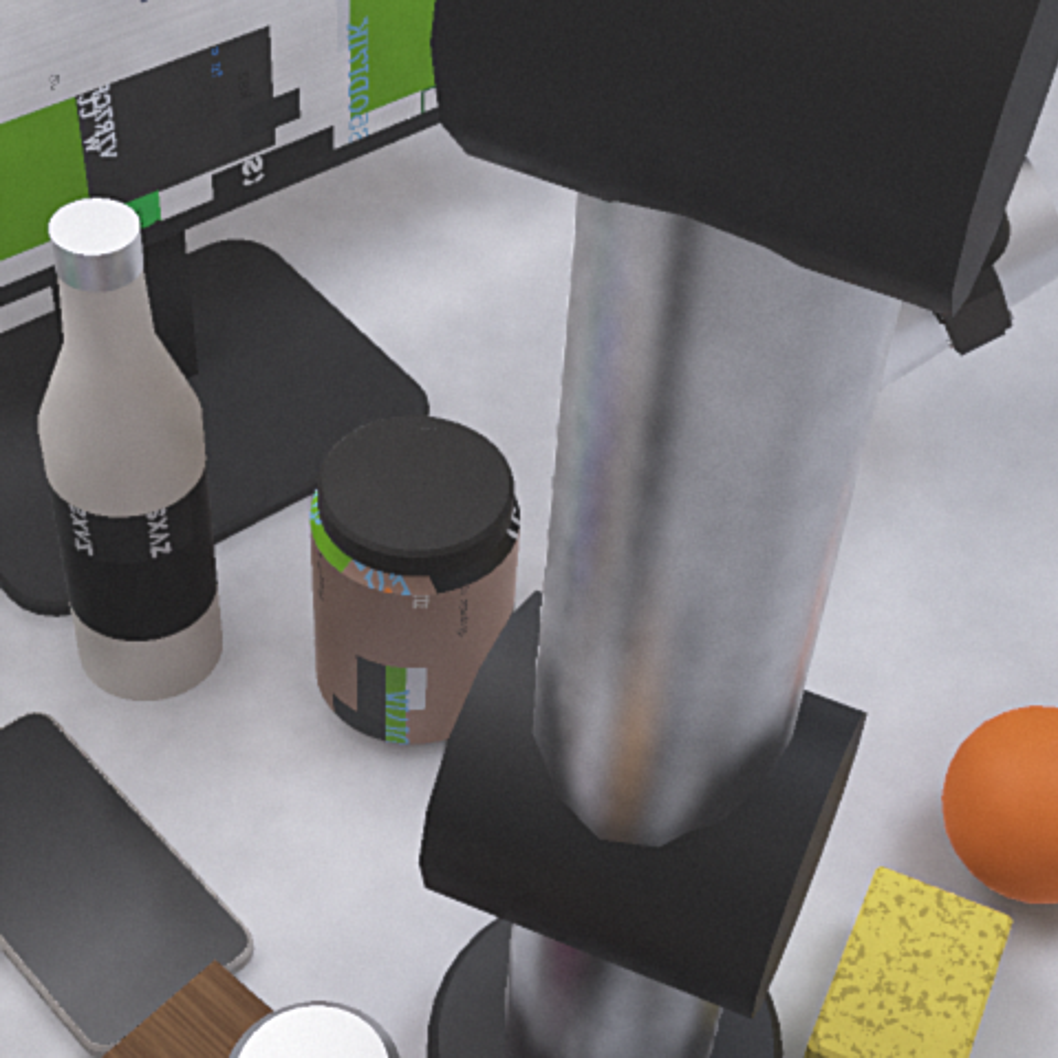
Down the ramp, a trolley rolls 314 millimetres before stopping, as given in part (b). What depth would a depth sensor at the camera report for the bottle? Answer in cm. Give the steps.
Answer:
True span ≈ 5.8 cm
Edges: (44, 463), (203, 436)
Span in pixels = sqrt((203 - 44)^2 + (463 - 436)^2) = 161 px
Focal length ≈ 1990 px
Depth = focal length * true span / span in pixels = 1990 * 5.8 / 161 = 71.7 cm
